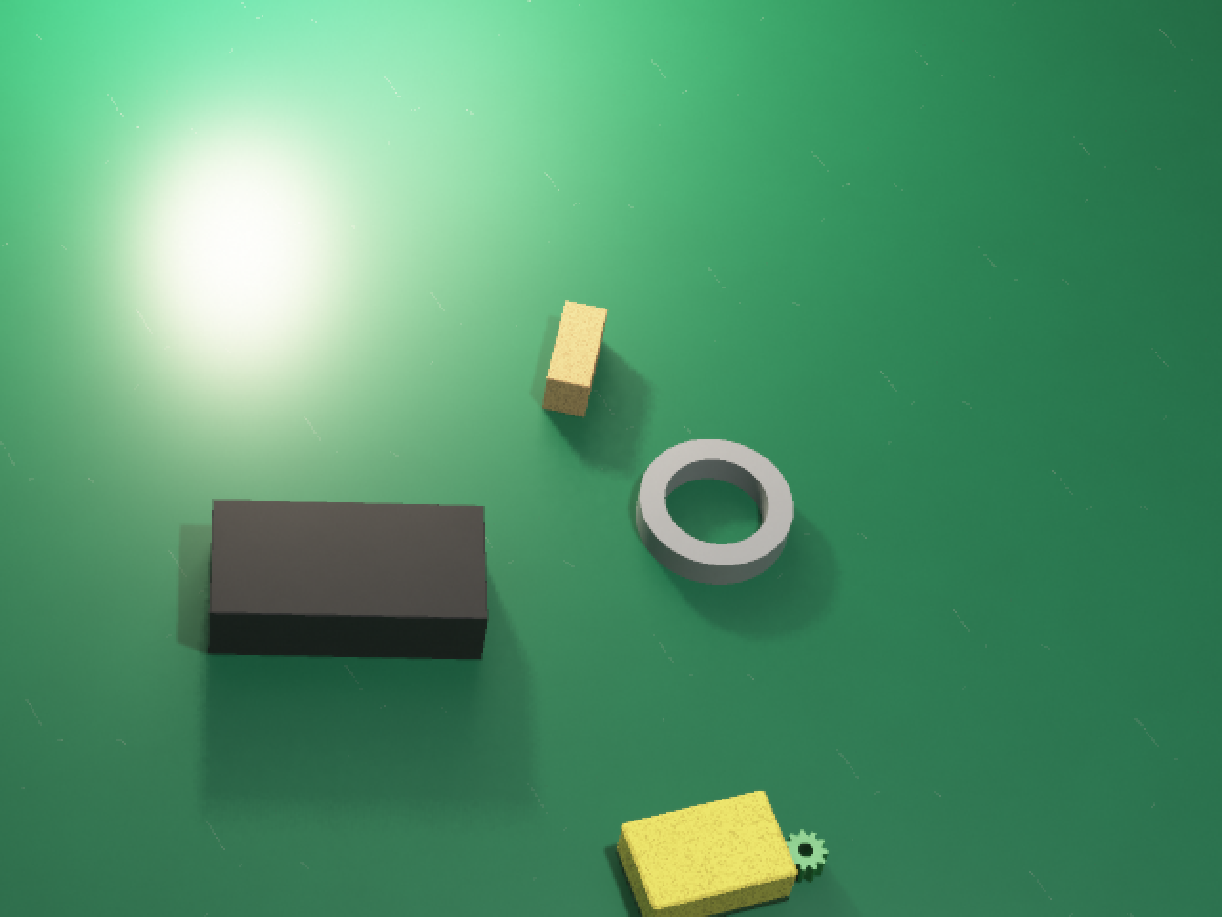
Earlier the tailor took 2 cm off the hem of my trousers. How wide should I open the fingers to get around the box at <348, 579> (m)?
roughly 0.11m
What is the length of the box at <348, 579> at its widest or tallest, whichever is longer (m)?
roughly 0.19m
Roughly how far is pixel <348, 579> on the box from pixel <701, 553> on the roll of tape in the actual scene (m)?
roughly 0.26m
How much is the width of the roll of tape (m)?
roughly 0.11m
